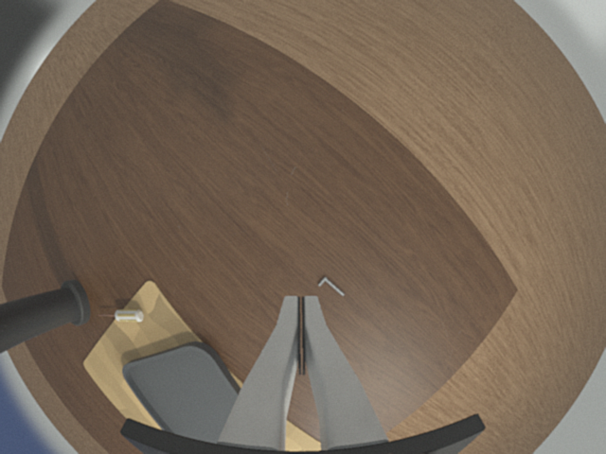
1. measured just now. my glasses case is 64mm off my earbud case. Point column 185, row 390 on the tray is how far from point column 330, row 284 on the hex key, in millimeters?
around 296mm
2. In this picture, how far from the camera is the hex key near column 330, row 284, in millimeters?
around 285mm
